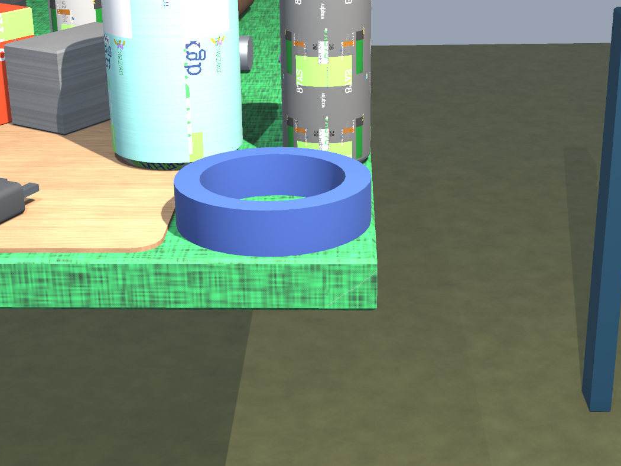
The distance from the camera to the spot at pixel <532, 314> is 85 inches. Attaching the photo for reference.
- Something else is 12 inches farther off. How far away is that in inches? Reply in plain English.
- That would be 97 inches.
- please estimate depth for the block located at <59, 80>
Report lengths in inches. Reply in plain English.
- 24 inches from the camera.
